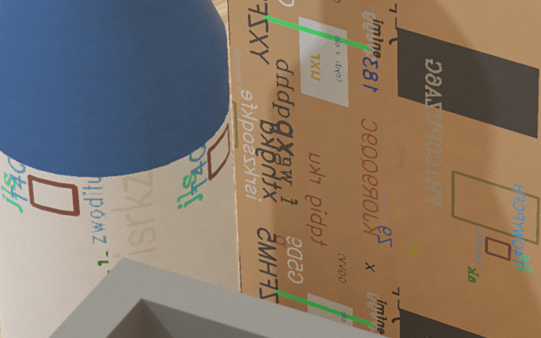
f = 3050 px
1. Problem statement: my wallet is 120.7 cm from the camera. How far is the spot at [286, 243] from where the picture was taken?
69.8 cm
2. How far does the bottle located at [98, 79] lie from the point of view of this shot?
59.4 cm
